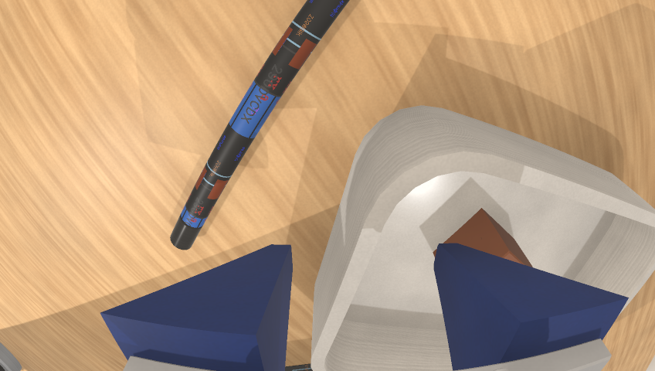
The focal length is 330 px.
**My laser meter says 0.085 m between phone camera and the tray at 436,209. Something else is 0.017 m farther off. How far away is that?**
0.102 m.

